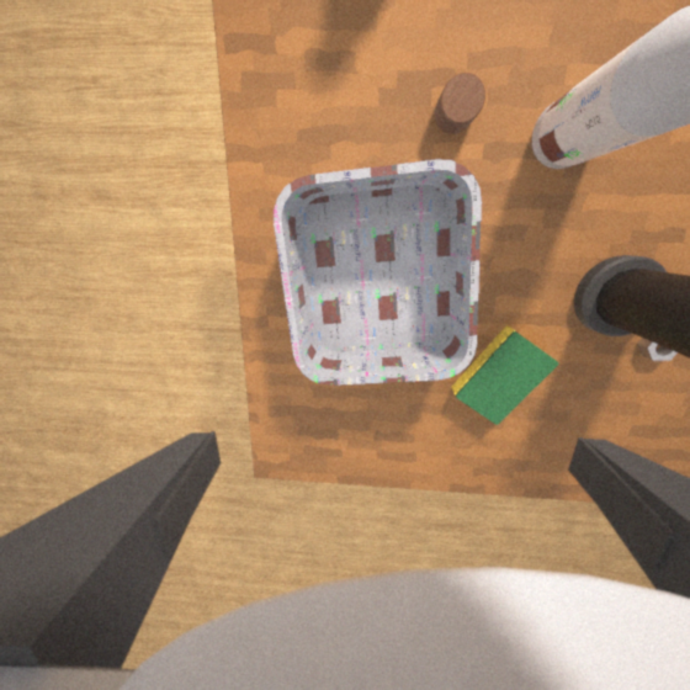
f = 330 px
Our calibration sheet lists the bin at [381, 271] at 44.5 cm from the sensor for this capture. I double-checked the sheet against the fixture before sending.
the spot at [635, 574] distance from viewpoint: 151 cm
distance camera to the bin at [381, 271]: 44.5 cm
